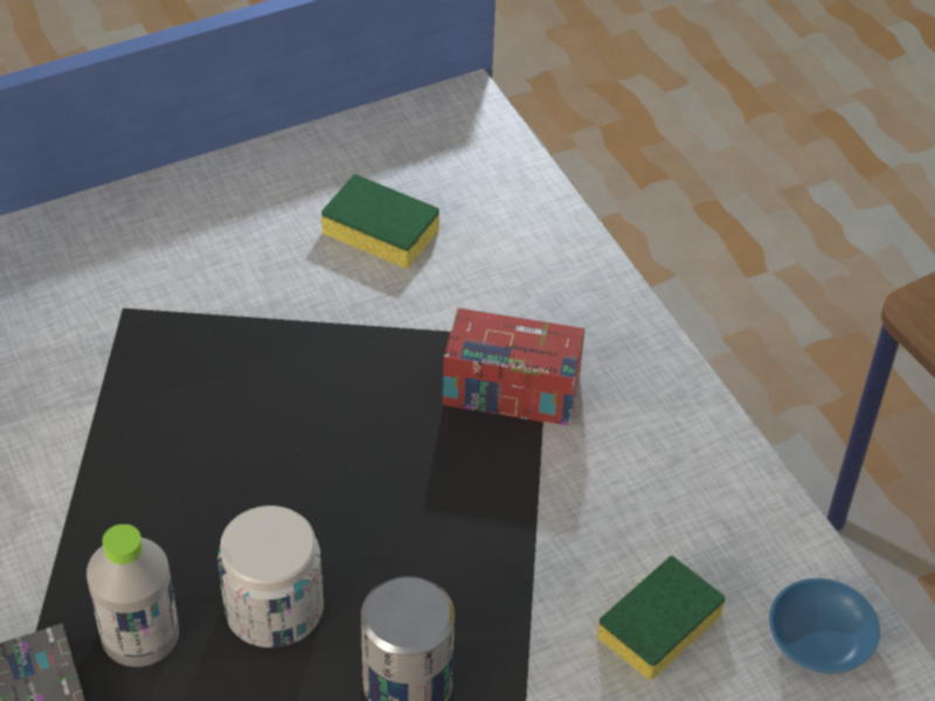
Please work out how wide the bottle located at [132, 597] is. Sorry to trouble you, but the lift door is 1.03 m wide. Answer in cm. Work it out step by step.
Depth: about 149.6 cm
Edges: (92, 603), (171, 587)
Span in the image = sqrt((171 - 92)^2 + (603 - 587)^2) = 81 px
Focal length: about 1850 px
Physical span = depth * span in the image / focal length = 149.6 * 81 / 1850 = 6.6 cm
